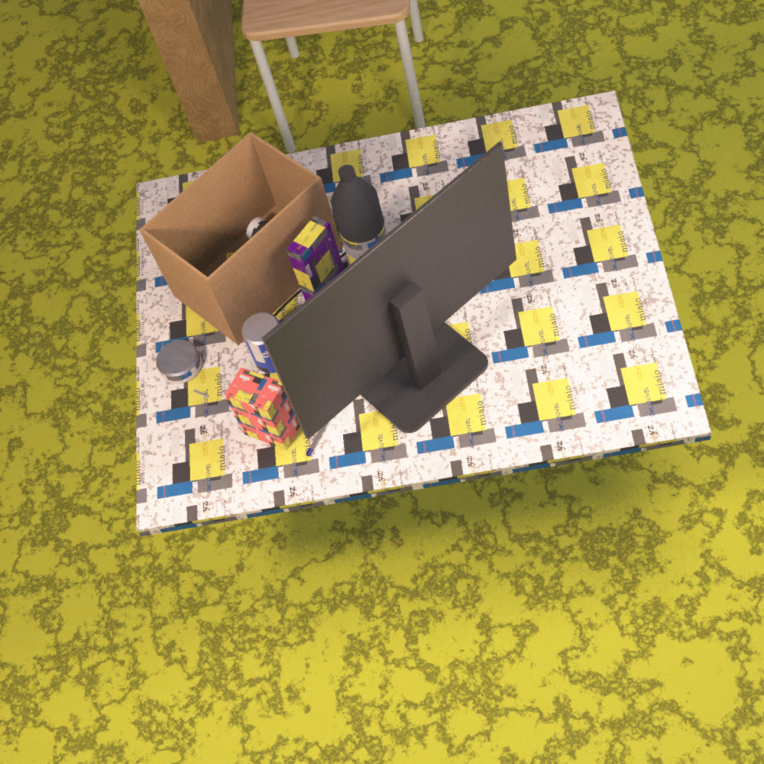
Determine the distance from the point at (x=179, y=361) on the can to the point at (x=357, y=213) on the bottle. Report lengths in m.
0.46 meters
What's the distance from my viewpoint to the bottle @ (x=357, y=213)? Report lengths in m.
2.33 meters
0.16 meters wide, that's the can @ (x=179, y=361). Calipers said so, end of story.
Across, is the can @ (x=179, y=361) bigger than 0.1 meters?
Yes
